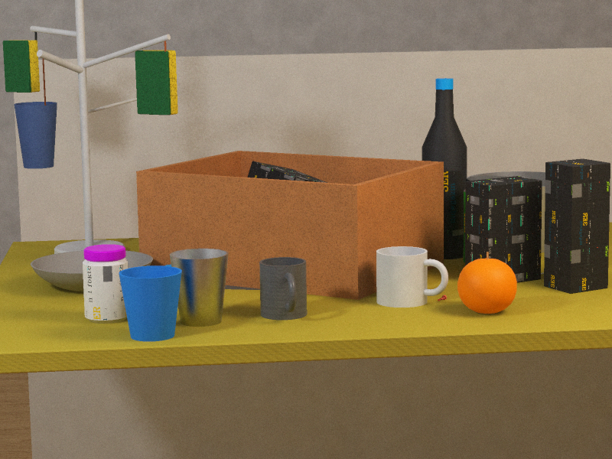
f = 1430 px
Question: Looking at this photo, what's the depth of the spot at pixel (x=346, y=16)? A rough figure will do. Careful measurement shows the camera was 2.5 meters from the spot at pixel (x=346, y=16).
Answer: That's 2.5 meters.

